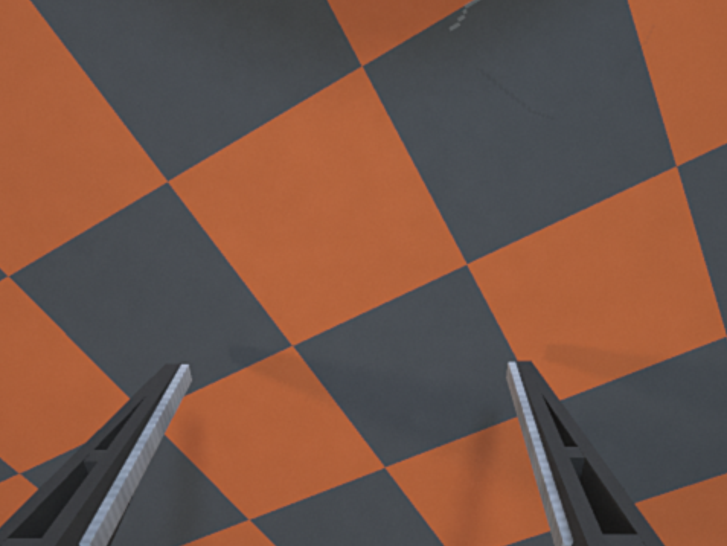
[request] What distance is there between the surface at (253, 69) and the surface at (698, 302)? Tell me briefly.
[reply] Measured point to point, the surface at (253, 69) and the surface at (698, 302) are 9.9cm apart.
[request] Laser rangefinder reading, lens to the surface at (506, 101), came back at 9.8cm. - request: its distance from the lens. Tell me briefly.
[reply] Seen from the camera, the surface at (506, 101) lies at a depth of 9.8cm.
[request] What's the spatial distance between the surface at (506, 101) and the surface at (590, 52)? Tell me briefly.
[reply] Between the surface at (506, 101) and the surface at (590, 52), the distance is 1.5cm.
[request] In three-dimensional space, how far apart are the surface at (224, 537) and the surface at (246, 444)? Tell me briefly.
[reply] Measured in 3D, the distance from the surface at (224, 537) to the surface at (246, 444) is 3.7cm.
